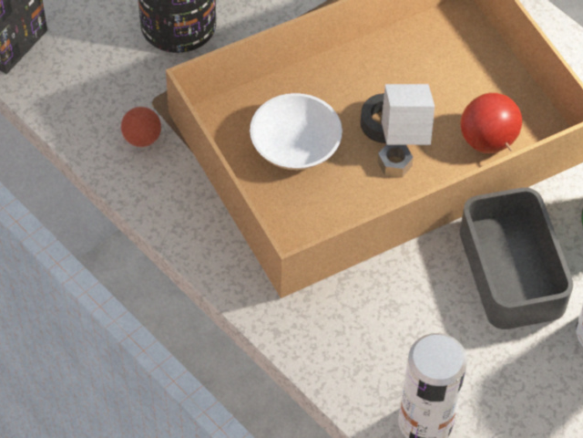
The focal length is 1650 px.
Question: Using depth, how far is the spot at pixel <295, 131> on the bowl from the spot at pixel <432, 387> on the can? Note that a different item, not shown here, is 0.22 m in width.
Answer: 0.4 m.

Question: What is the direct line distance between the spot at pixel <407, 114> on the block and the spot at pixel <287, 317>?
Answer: 0.24 m.

